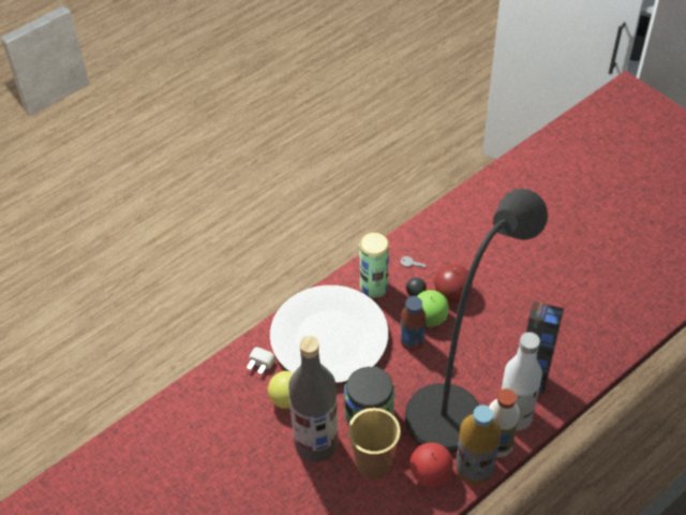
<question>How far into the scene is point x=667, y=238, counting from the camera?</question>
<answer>I'd say 2.17 m.</answer>
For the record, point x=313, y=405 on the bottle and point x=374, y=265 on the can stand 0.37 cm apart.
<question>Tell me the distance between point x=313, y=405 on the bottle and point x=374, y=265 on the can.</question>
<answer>That 0.37 cm doesn't fit this picture. I'd estimate 0.37 m.</answer>
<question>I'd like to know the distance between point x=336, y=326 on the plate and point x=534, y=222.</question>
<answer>Looks like 0.47 m.</answer>
